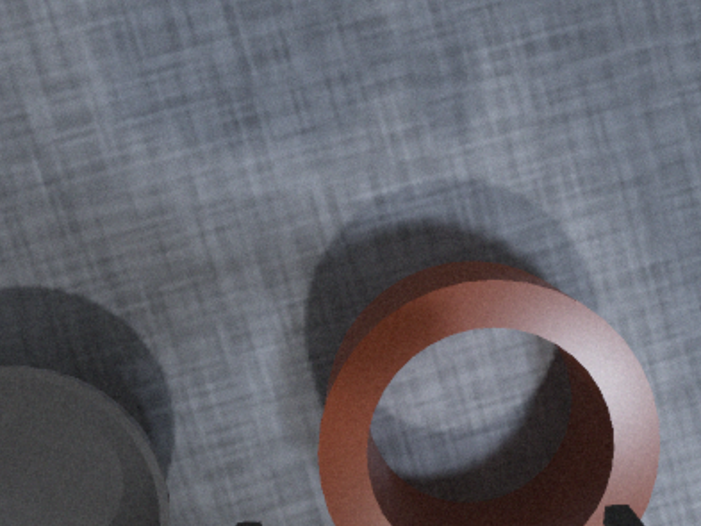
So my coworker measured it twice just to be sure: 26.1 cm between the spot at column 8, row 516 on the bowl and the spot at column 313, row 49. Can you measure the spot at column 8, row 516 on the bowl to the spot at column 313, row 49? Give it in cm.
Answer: 26.1 cm
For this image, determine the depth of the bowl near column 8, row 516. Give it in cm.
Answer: The depth is 37 cm.
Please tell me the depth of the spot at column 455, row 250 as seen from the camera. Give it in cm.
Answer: 35.5 cm.
